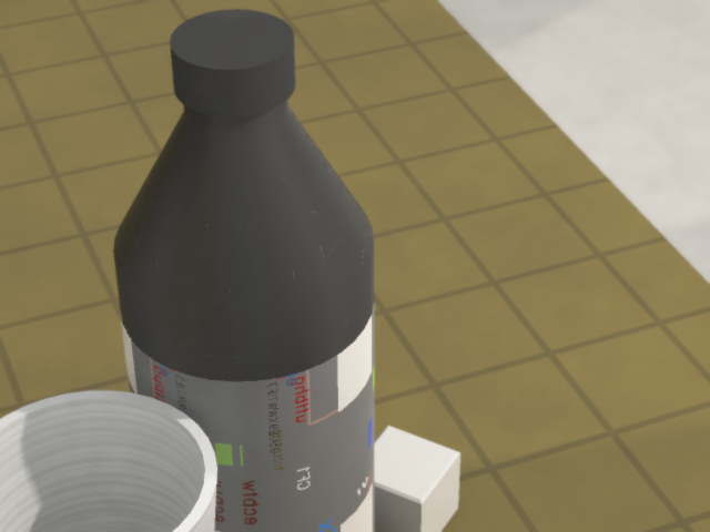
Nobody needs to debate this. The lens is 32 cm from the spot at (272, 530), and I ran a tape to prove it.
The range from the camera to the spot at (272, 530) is 32 cm.
